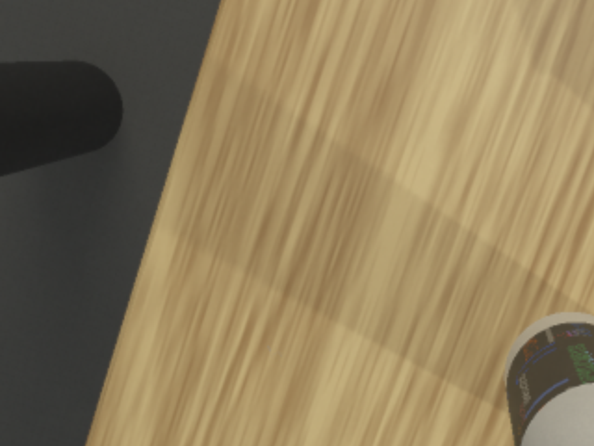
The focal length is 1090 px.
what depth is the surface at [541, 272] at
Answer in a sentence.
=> The camera is 0.363m from the surface at [541, 272].
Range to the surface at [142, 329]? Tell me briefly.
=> Roughly 0.385m from the viewpoint.
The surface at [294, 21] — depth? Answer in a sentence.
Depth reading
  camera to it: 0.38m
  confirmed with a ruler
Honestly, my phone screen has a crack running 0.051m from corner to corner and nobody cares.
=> It's 0.38m away.
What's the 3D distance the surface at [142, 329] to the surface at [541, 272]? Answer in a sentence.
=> I get 0.145m.
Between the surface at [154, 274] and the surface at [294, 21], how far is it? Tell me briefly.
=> 0.101m
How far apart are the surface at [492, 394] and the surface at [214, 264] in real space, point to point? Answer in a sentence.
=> It comes to 0.11m.
